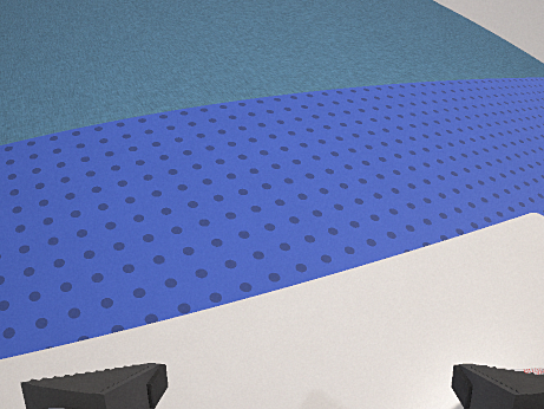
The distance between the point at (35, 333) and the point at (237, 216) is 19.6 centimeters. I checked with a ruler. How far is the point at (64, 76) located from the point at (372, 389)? 291.9 centimeters
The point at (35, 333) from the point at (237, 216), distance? 19.6 centimeters
